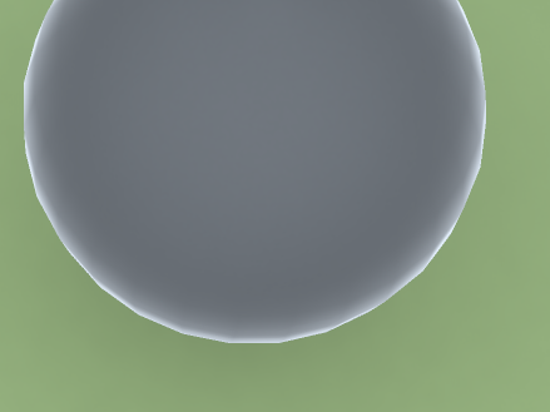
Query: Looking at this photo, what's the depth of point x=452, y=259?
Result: approximately 26.3 cm
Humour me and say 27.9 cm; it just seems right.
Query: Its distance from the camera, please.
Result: approximately 26.3 cm
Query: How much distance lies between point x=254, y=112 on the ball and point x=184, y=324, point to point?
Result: approximately 3.7 cm
